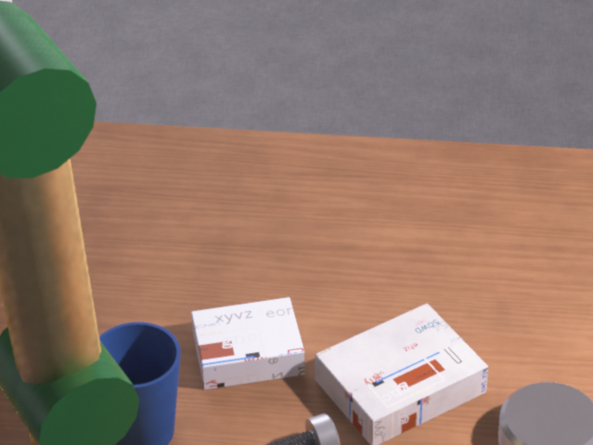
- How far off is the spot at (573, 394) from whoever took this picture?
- Approx. 148 centimetres
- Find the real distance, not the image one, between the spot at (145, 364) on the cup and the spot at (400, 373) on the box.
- Approx. 22 centimetres
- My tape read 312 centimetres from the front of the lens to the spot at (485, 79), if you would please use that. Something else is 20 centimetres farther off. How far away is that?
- 332 centimetres
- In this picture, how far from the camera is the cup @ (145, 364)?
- Approx. 149 centimetres
